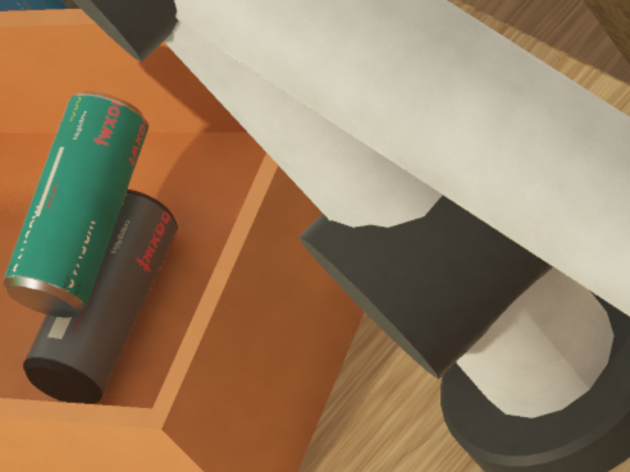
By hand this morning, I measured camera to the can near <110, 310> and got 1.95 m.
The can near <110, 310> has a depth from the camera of 1.95 m.
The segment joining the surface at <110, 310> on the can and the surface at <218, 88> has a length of 0.38 m.
